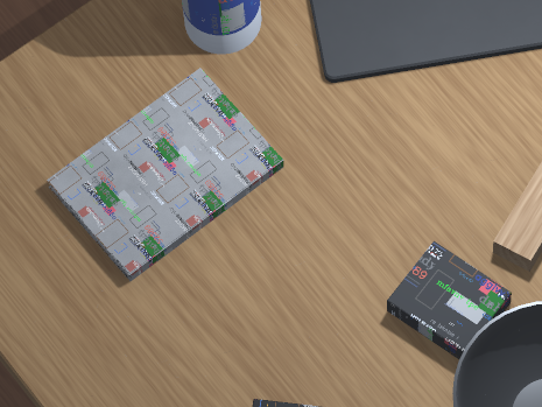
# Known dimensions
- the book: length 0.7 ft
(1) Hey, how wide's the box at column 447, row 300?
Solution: 0.3 ft
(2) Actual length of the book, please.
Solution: 0.7 ft
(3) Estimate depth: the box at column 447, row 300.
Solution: 11.3 ft
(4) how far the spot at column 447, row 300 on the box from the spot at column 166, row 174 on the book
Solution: 1.1 ft
